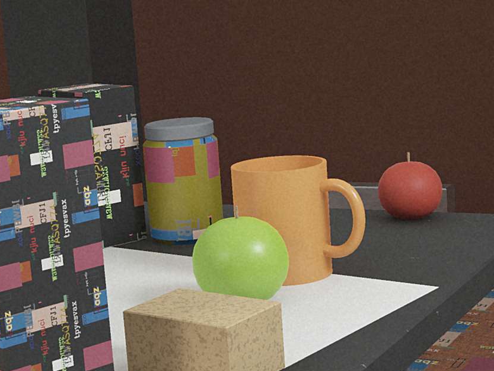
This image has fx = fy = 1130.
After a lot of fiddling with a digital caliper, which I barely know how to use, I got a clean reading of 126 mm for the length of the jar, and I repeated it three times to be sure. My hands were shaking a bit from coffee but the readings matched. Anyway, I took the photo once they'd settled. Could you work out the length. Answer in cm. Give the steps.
Physical span ≈ 12.6 cm (from the question)
So the length is 12.6 cm.
